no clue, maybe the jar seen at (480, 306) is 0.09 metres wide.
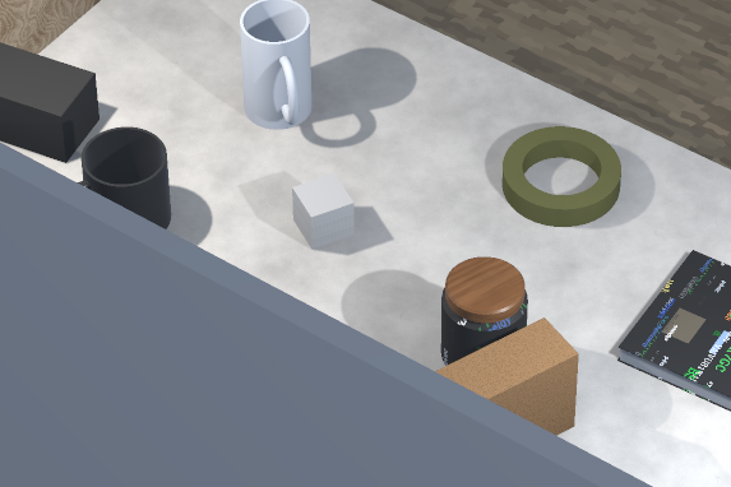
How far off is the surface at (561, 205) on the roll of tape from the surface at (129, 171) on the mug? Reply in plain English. A straight line from the surface at (129, 171) on the mug to the surface at (561, 205) on the roll of tape would be 0.42 metres long.
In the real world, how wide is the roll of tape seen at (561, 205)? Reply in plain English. For the roll of tape seen at (561, 205), the width is 0.11 metres.
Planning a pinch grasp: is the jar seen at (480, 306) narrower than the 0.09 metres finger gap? yes
